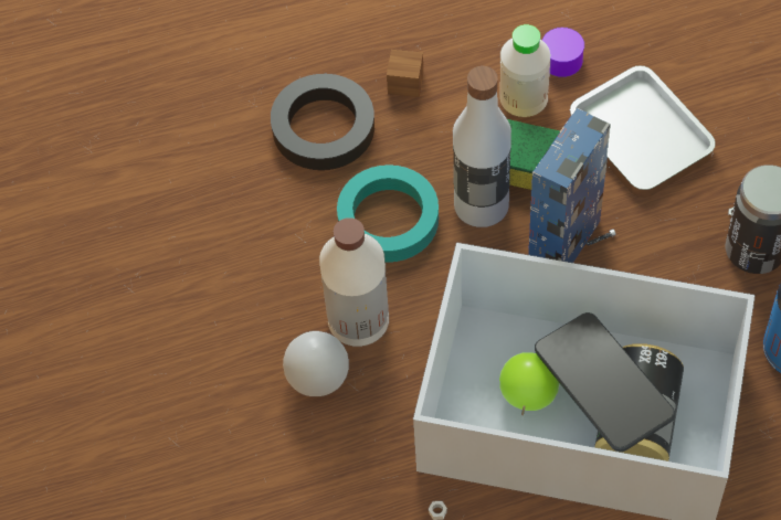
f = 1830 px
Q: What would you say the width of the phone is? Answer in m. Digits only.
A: 0.07
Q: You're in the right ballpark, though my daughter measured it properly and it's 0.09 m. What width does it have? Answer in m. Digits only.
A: 0.09
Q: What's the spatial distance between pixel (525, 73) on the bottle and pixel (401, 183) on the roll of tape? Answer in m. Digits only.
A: 0.22
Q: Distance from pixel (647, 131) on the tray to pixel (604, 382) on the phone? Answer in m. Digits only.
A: 0.45
